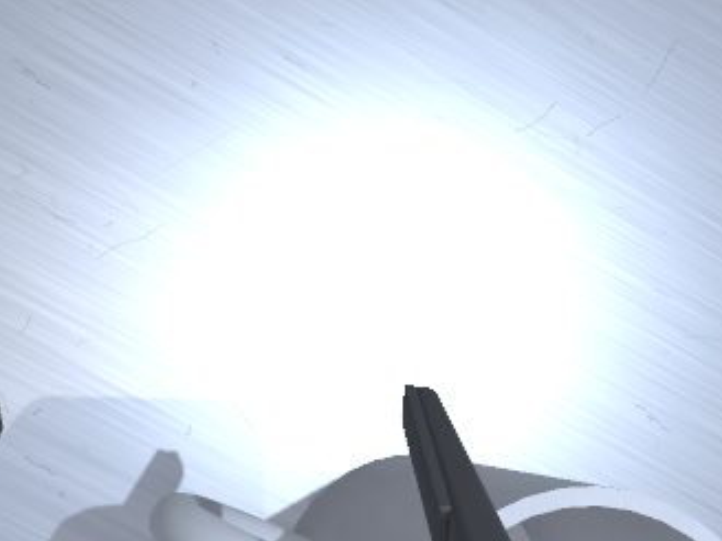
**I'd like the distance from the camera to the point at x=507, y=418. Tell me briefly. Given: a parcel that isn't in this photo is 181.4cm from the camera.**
21.9cm from the camera.

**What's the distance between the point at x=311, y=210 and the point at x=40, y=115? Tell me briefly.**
It's about 7.3cm.

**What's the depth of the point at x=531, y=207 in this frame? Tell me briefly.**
Roughly 23.1cm.

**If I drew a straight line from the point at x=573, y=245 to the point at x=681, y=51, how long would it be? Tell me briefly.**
approx 7.2cm

